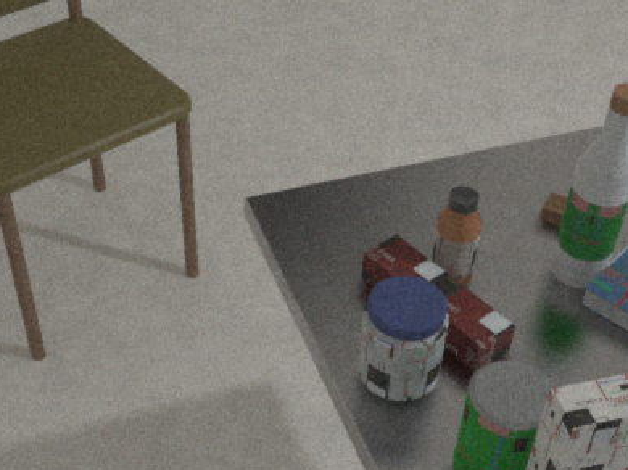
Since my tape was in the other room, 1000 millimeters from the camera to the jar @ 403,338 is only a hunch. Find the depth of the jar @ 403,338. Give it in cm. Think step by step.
Actual span ~ 11.7 cm
Opposite edges: (397, 400), (409, 277)
Span in pixels = sqrt((409 - 397)**2 + (400 - 277)**2) = 124 px
Focal length ~ 1010 px
Distance from the camera = focal length * actual span / span in pixels = 1010 * 11.7 / 124 = 95.3 cm
